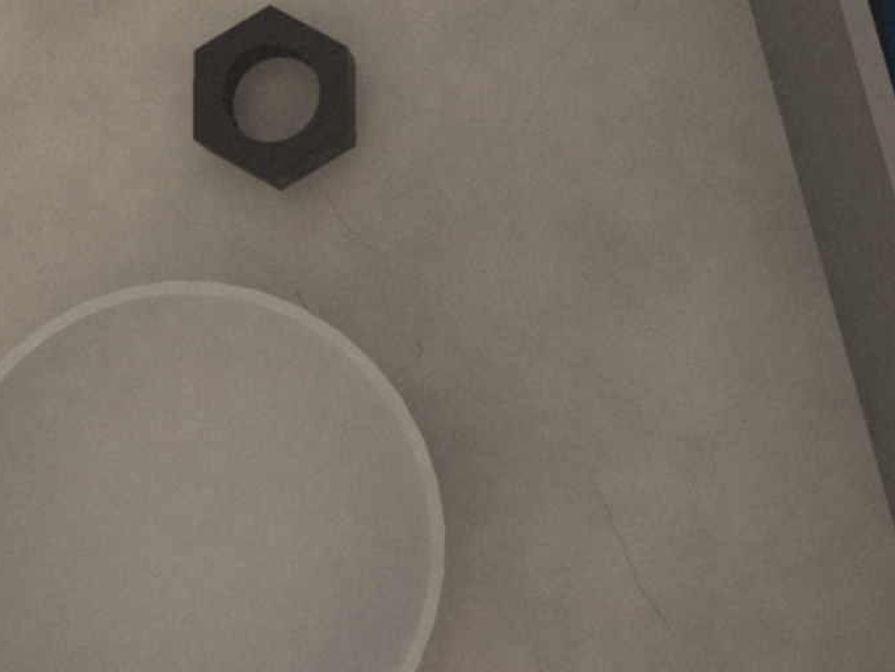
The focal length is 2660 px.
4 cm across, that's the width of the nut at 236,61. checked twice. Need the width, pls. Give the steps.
Real span = 4.0 cm (your figure)
So the width is 4.0 cm.
